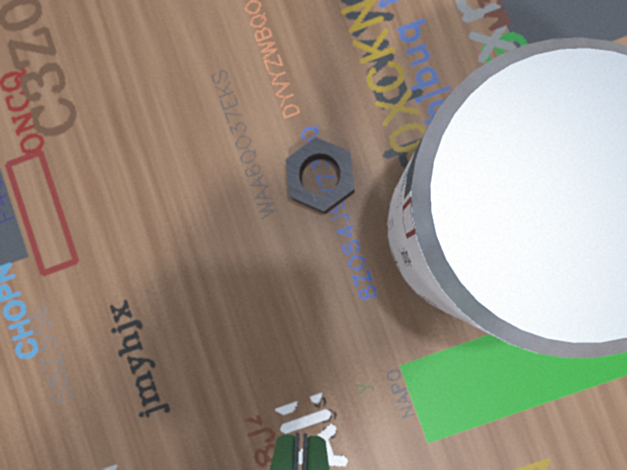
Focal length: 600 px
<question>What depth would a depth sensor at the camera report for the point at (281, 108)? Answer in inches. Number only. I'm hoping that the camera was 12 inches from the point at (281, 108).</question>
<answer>9.9</answer>
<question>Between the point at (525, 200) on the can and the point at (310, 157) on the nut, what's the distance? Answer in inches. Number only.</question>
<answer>4.6</answer>
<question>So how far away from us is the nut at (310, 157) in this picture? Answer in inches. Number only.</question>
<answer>9.4</answer>
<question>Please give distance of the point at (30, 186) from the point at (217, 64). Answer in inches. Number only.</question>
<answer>3.8</answer>
